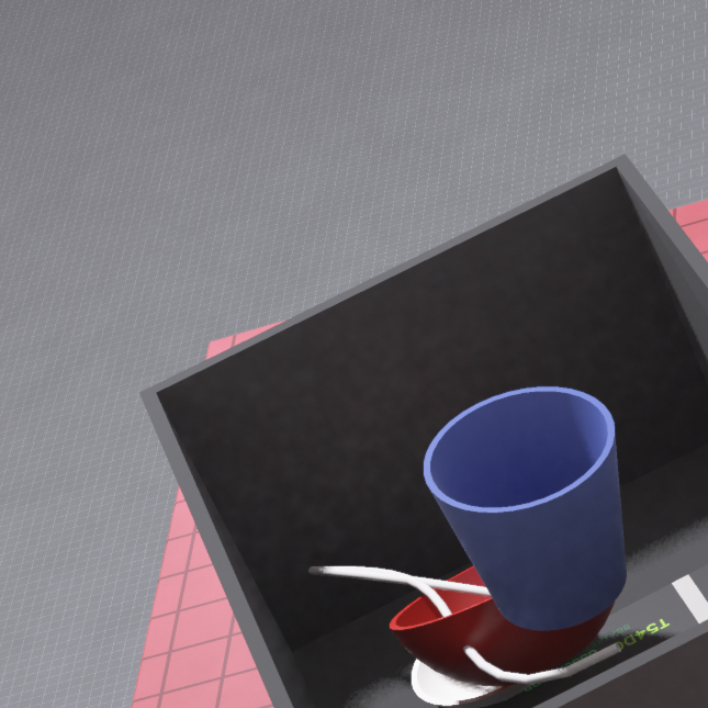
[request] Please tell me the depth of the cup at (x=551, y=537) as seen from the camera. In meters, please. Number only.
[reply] 1.58
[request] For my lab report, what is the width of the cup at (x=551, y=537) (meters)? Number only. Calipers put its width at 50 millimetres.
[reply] 0.05
